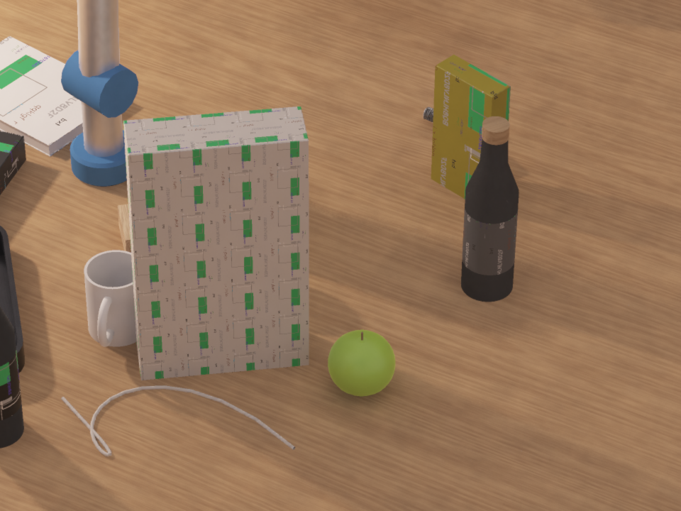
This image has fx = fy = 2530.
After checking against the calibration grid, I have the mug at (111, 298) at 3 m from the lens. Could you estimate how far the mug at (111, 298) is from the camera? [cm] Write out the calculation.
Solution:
Distance from the camera ≈ 300.0 cm (as stated)
There's nothing to calculate: the depth is 300.0 cm.
